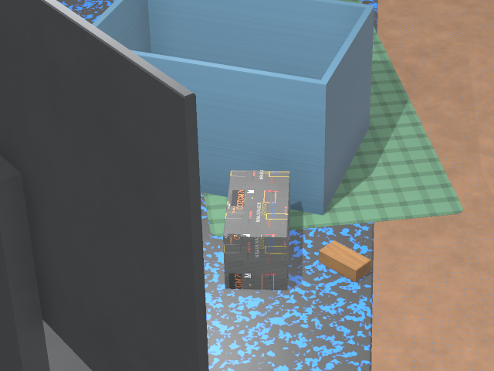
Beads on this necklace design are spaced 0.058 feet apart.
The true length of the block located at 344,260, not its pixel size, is 0.2 feet.
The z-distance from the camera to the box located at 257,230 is 4.1 feet.
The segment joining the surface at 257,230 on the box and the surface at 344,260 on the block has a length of 0.4 feet.
